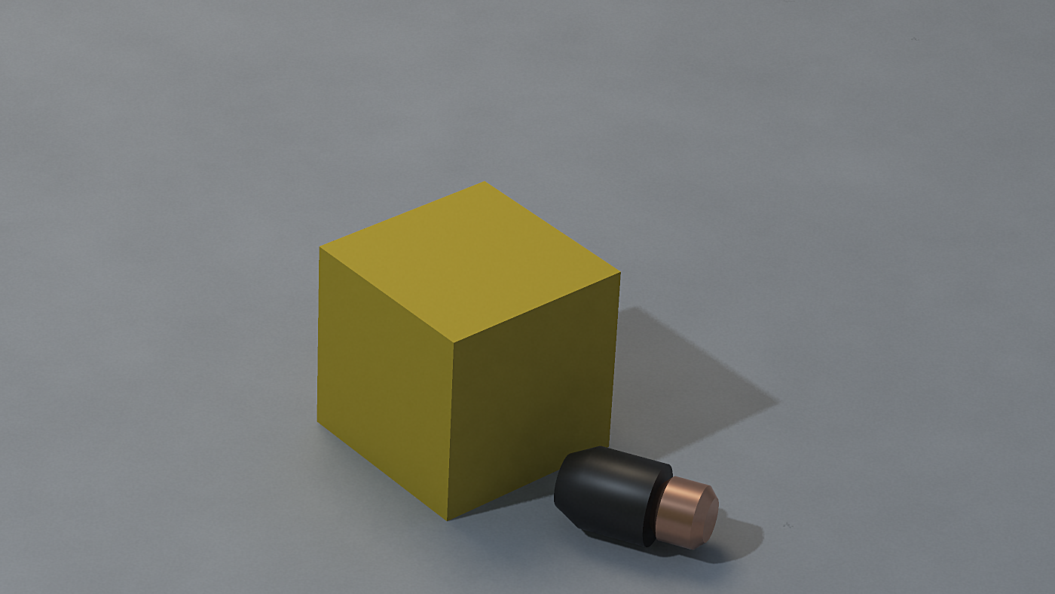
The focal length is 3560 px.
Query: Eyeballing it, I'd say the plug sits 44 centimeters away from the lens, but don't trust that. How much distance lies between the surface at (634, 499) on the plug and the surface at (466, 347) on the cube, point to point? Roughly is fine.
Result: 6 centimeters
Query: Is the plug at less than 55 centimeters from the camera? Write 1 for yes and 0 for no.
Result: 0
